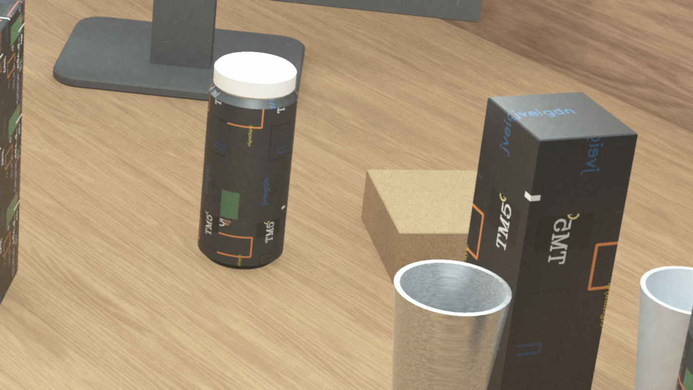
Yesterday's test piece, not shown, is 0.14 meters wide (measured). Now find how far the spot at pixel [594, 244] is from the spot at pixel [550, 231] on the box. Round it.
0.04 meters

